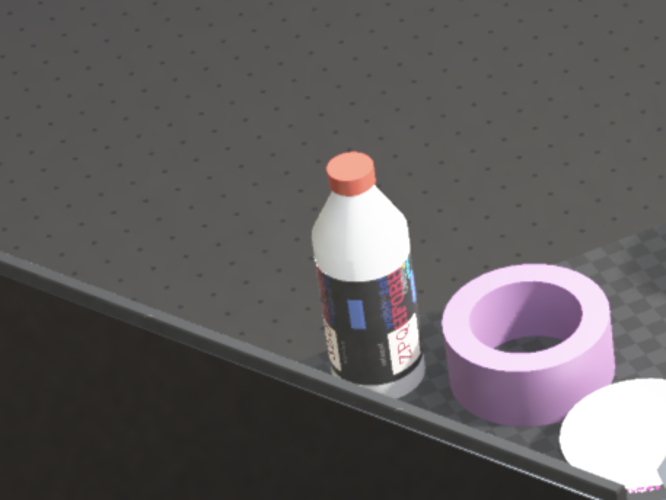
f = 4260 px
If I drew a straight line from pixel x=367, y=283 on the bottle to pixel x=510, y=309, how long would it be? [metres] Approximately 0.13m.
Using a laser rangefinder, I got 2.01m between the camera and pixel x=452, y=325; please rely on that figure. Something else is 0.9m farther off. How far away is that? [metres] Going by the figure you gave, it's 2.91m.
